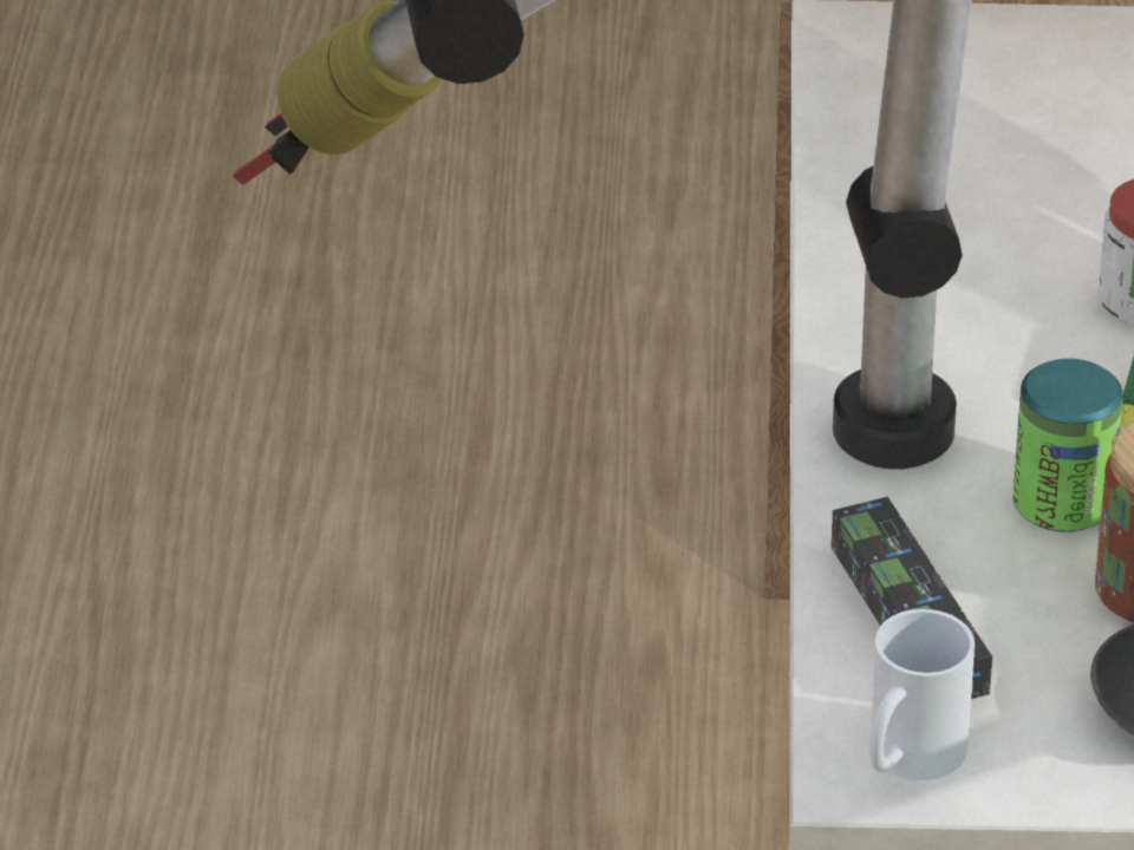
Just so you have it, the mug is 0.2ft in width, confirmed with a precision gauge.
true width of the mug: 0.2ft.
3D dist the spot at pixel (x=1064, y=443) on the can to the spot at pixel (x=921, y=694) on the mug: 0.9ft.
